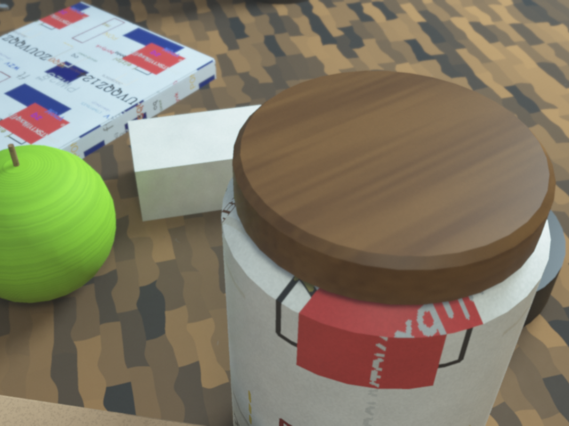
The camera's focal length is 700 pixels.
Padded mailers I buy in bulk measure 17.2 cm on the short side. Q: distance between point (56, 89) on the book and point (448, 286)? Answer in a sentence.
That's roughly 34.2 cm.

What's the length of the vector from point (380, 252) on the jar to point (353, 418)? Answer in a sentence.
The distance is about 5.4 cm.

